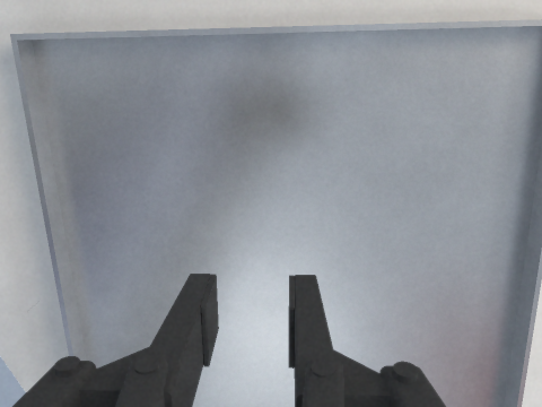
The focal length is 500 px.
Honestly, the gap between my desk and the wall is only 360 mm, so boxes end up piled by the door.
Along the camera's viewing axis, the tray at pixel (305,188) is 266 mm out.
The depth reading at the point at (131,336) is 296 mm.
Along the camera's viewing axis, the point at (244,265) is 280 mm out.
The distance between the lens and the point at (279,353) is 299 mm.
